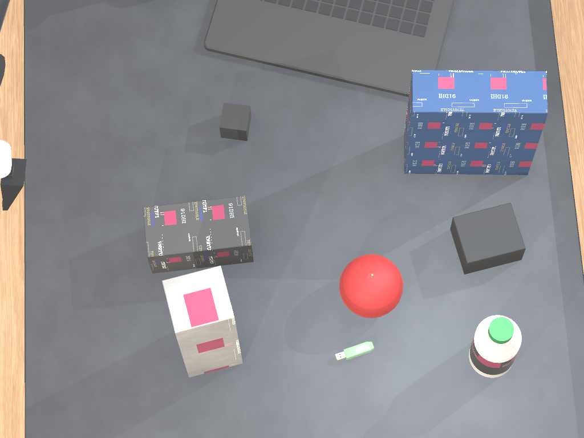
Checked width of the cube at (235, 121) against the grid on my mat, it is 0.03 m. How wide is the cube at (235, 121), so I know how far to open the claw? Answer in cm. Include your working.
Actual span ≈ 3.0 cm (as stated)
Answer: 3.0 cm
